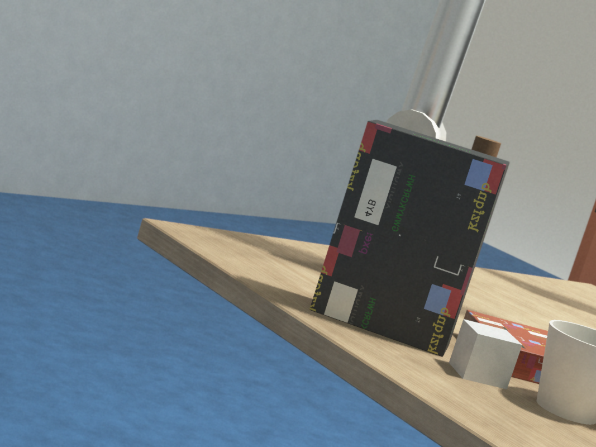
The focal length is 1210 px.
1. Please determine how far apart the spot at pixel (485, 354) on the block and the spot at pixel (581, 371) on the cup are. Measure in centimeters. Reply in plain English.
Straight-line distance, the spot at pixel (485, 354) on the block to the spot at pixel (581, 371) on the cup: 10 cm.
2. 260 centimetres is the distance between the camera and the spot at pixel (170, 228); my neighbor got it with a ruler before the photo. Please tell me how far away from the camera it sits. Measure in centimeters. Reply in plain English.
In camera coordinates, the spot at pixel (170, 228) has a depth of 260 cm.
